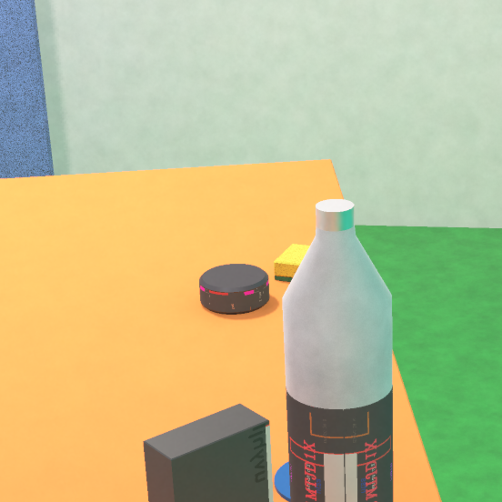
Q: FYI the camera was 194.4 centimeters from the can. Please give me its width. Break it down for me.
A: Depth = 194.4 cm (given)
Edges: (199, 289), (268, 289)
Size in the image = 268 - 199 = 69 px
Focal length: about 1380 px
Actual size = depth * size in the image / focal length = 194.4 * 69 / 1380 = 9.7 cm
